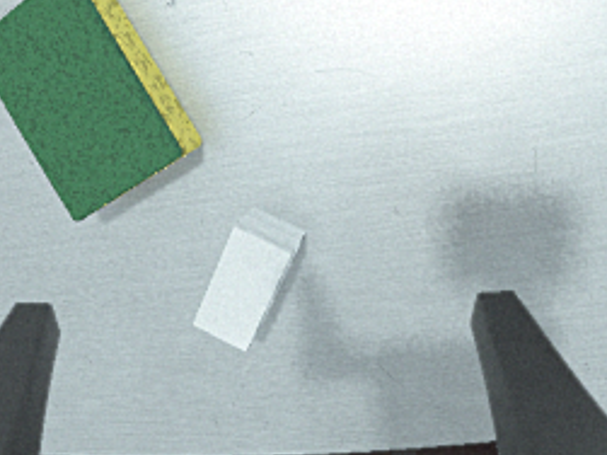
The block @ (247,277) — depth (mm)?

approximately 321 mm

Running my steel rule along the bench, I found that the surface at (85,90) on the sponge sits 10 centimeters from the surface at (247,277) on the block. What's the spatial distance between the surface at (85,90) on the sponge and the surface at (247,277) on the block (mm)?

100 mm

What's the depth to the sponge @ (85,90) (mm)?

approximately 297 mm

